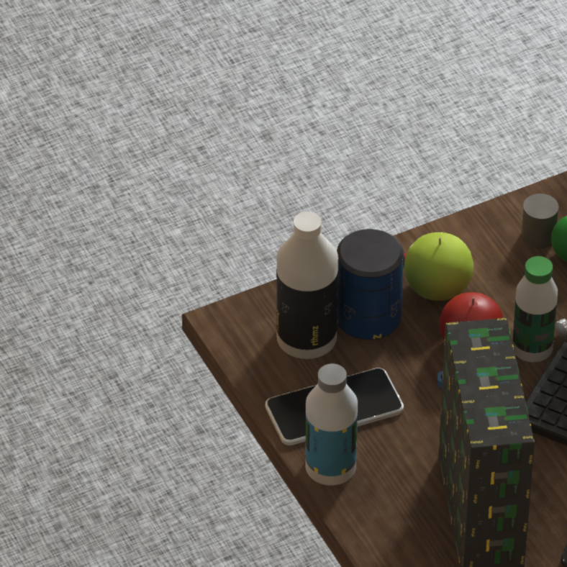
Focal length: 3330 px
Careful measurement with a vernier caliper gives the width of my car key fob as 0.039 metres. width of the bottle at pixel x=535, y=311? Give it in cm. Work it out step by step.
Depth ≈ 366.4 cm
Endpoints: (515, 307), (555, 310)
Span in the image = sqrt((555 - 515)^2 + (310 - 307)^2) = 40 px
Physical span = depth * span in the image / focal length = 366.4 * 40 / 3330 = 4.4 cm
